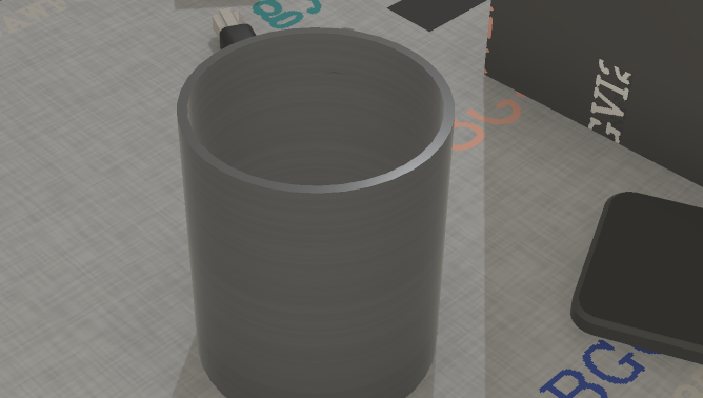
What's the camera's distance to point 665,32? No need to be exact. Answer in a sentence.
Measured from the camera, point 665,32 is 47 centimeters away.
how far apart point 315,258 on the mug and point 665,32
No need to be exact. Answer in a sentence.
The 3D distance between point 315,258 on the mug and point 665,32 comes to 18 centimeters.
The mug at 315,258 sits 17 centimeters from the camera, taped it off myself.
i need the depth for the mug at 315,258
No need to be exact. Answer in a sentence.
The range from the camera to the mug at 315,258 is 17 centimeters.
